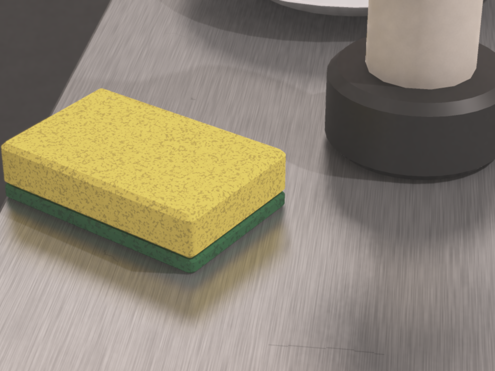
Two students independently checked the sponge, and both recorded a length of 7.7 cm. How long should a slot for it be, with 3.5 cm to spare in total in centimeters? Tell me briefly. Going by the figure you gave, it's 11.2 cm.
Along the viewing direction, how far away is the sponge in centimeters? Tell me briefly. Depth: 38.1 cm.
